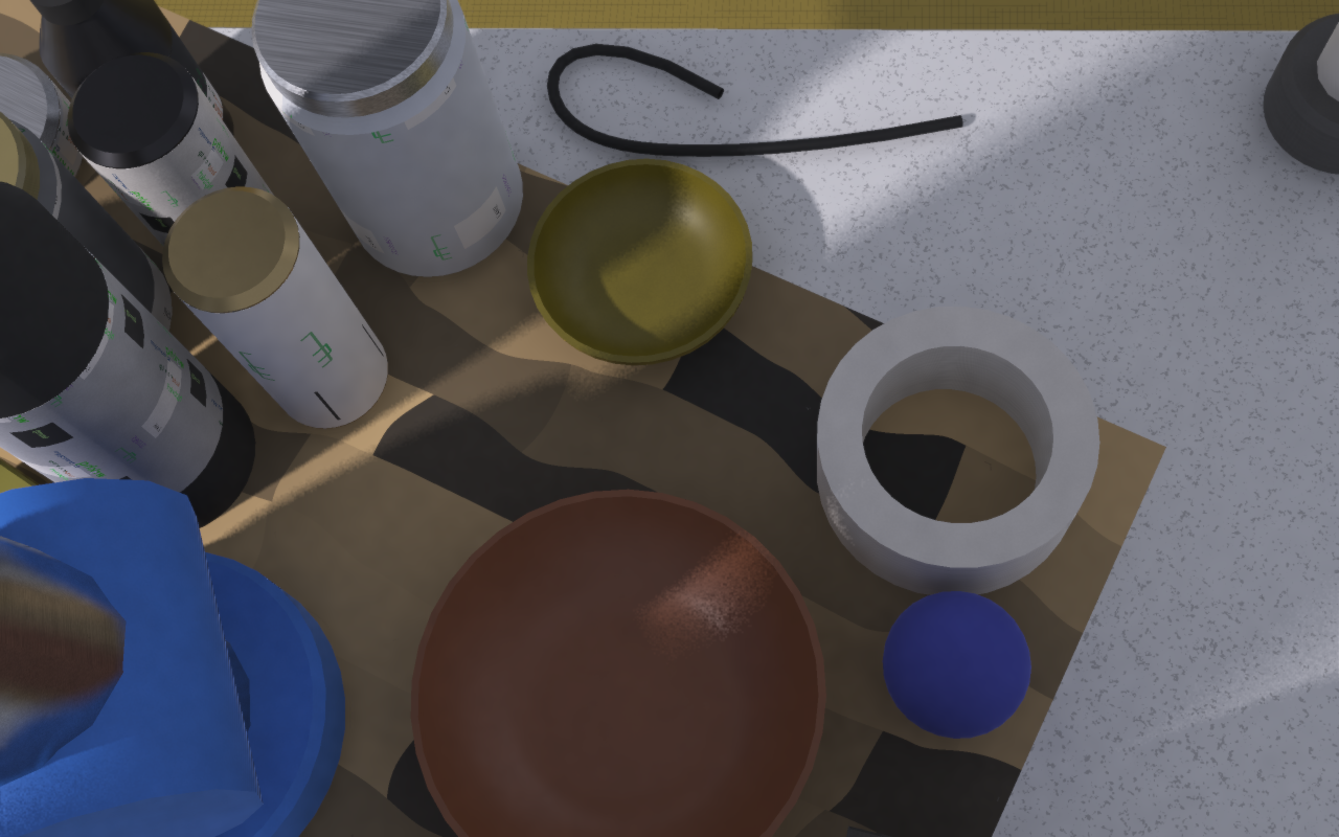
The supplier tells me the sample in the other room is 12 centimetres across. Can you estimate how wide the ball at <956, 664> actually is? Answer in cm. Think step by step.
Distance from the camera ≈ 56.2 cm
Opposite edges: (883, 664), (1030, 664)
Span in pixels = 1030 − 883 = 147 px
Focal length ≈ 1460 px
Physical span = distance from the camera × span in pixels / focal length = 56.2 × 147 / 1460 = 5.7 cm
